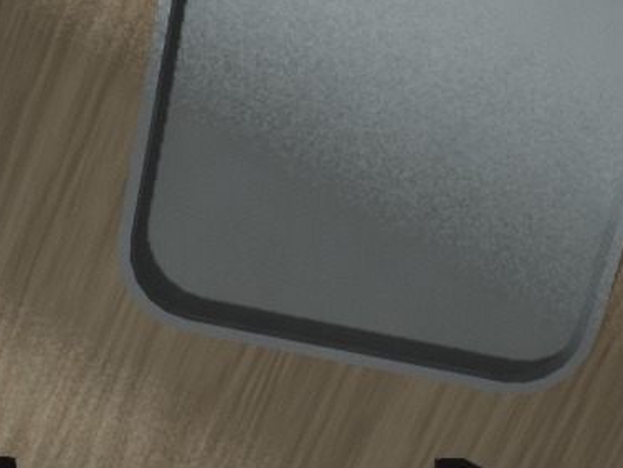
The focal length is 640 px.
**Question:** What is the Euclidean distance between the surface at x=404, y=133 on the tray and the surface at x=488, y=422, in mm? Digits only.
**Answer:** 150

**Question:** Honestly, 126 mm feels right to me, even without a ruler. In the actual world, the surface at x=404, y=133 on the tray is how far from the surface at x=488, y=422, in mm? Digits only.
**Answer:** 150

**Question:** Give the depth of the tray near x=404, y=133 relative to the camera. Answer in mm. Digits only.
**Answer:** 294

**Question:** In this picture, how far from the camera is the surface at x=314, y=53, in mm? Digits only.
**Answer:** 286

